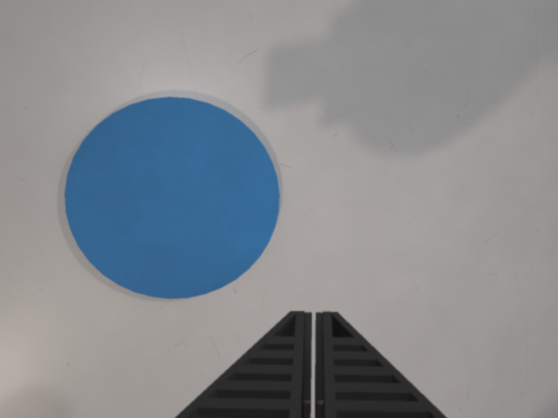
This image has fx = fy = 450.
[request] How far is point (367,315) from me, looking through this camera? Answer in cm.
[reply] 24.1
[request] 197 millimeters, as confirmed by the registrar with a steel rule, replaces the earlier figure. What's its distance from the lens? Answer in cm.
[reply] 19.7
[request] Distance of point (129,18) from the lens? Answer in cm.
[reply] 15.2
